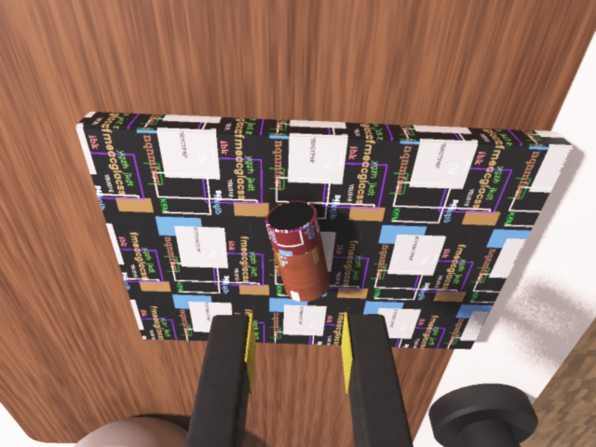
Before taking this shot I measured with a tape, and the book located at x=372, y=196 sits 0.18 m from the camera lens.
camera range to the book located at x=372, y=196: 0.18 m
